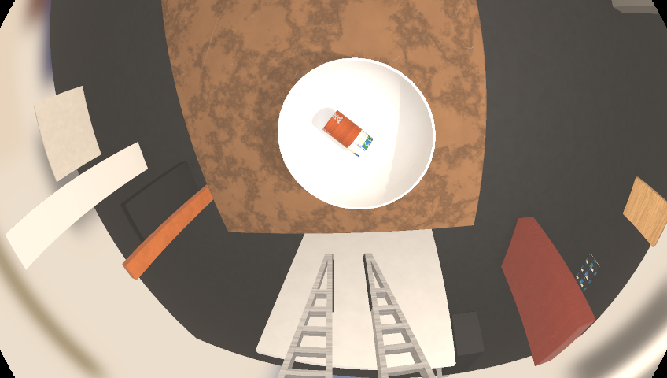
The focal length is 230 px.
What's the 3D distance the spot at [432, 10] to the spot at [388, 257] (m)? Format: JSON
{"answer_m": 0.72}
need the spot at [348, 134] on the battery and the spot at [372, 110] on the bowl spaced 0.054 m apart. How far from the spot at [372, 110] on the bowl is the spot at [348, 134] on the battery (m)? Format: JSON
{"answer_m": 0.051}
